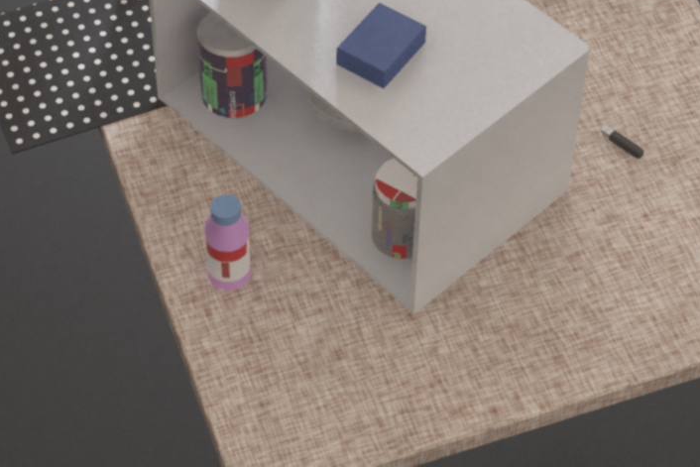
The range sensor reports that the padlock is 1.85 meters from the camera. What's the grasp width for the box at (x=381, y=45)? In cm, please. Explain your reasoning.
Distance from the camera ≈ 196.2 cm
Opposite edges: (355, 74), (406, 16)
Size in the image = √((406 − 355)² + (74 − 16)²) = 77 px
Focal length ≈ 2000 px
True size = distance from the camera × size in the image ÷ focal length = 196.2 × 77 ÷ 2000 = 7.6 cm
